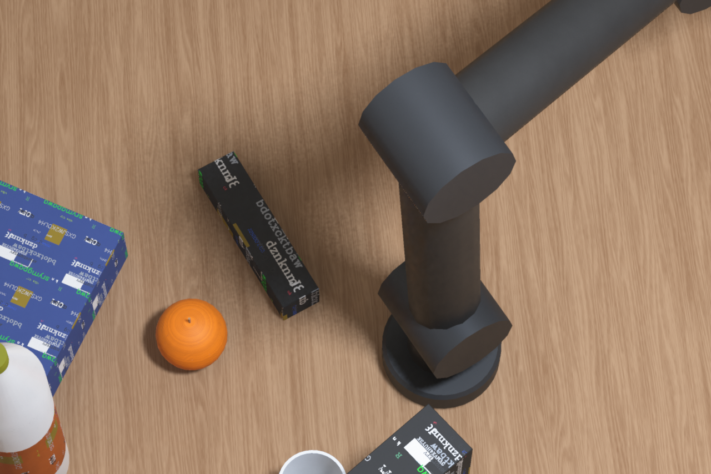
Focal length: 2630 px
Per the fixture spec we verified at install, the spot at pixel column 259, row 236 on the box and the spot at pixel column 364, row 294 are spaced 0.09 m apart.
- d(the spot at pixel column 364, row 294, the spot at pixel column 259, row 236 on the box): 0.09 m
